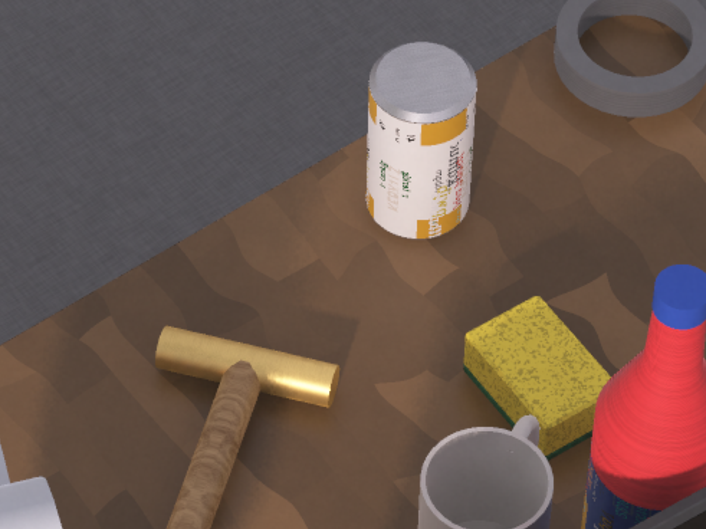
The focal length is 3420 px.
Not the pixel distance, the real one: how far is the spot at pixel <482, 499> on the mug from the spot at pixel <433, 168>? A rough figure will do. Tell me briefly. Around 0.2 meters, point to point.
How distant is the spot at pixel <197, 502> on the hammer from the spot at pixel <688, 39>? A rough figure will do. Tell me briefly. Around 0.5 meters, point to point.
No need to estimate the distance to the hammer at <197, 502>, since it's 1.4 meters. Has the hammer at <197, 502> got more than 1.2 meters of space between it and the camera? Yes.
